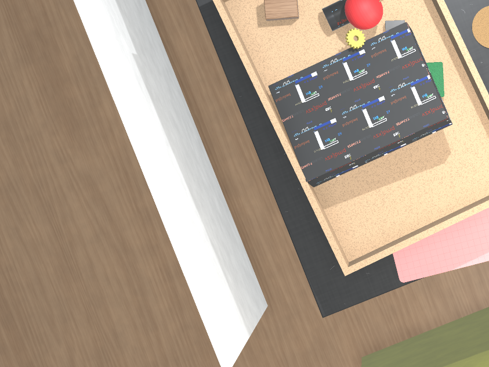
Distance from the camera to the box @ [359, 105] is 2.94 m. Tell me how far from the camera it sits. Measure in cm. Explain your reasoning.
Depth ~ 294.0 cm (given)
Answer: 294.0 cm
